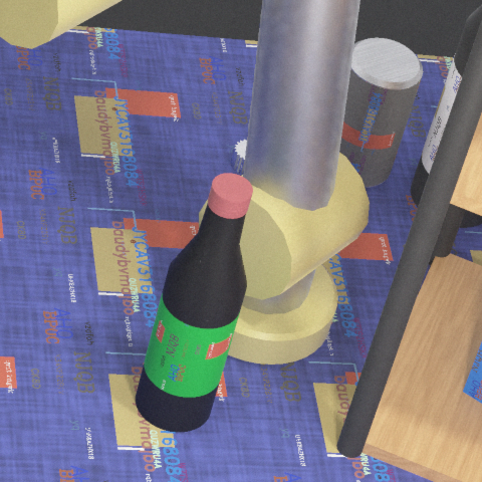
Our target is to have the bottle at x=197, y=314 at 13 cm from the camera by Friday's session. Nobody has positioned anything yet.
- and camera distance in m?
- about 1.89 meters
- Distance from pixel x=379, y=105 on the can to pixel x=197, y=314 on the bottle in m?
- about 0.35 meters
